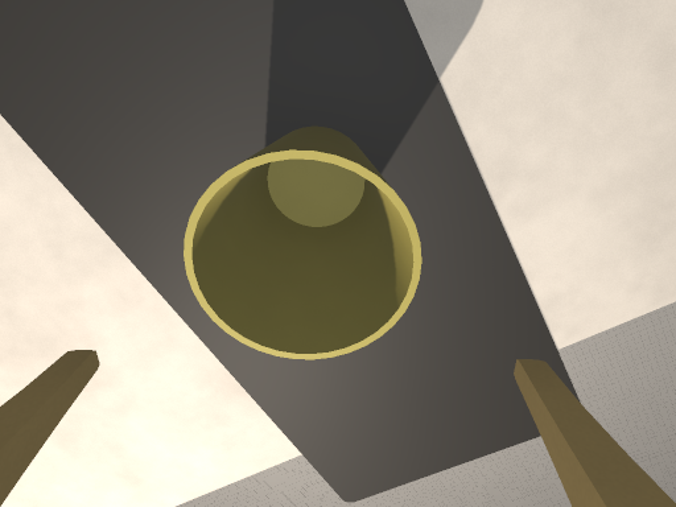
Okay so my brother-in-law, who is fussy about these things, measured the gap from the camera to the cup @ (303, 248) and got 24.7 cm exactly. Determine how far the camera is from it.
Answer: The answer is 24.7 cm.
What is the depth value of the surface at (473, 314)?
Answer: The camera is 30.1 cm from the surface at (473, 314).
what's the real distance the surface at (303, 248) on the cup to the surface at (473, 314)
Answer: I get 13.1 cm.
